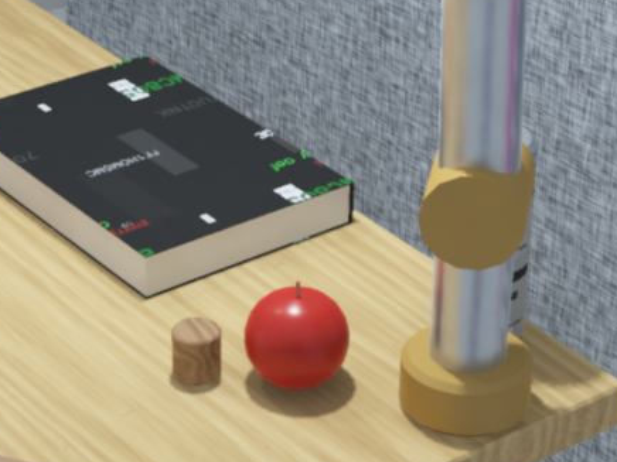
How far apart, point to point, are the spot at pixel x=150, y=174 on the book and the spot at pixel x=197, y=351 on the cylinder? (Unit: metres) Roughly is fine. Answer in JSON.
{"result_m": 0.2}
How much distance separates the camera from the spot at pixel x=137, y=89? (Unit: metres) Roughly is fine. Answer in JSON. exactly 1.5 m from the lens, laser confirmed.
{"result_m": 1.5}
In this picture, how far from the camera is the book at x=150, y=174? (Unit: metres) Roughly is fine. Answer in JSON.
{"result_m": 1.4}
